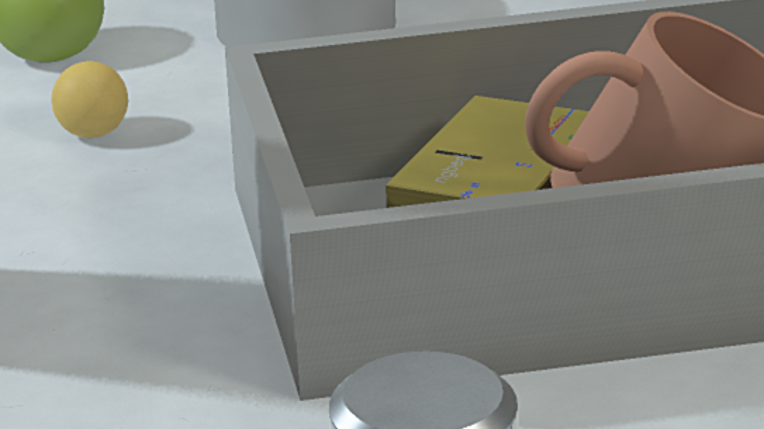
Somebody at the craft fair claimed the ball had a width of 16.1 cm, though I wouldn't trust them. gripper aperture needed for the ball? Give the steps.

Depth ~ 108.9 cm
Edges: (52, 99), (127, 99)
Size in the image = 127 - 52 = 75 px
Focal length ~ 2130 px
Real size = depth * size in the image / focal length = 108.9 * 75 / 2130 = 3.8 cm
